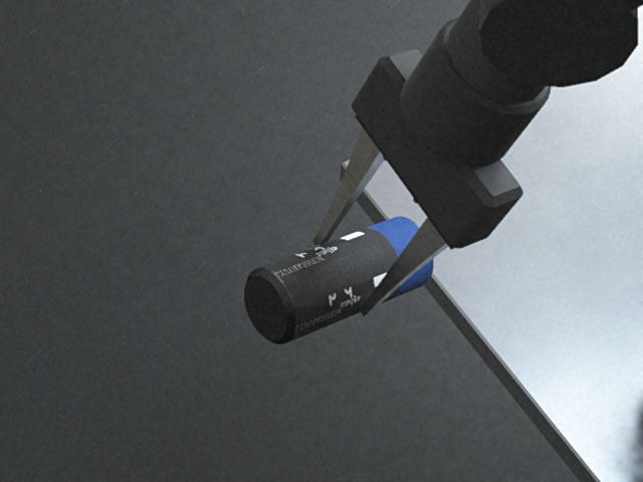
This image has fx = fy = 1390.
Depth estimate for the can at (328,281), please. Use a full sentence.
Seen from the camera, the can at (328,281) lies at a depth of 36in.
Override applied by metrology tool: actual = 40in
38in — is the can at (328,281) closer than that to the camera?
nope
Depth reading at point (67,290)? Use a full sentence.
Seen from the camera, point (67,290) lies at a depth of 86in.
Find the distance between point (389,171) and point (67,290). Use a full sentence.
A straight line from point (389,171) to point (67,290) would be 39in long.
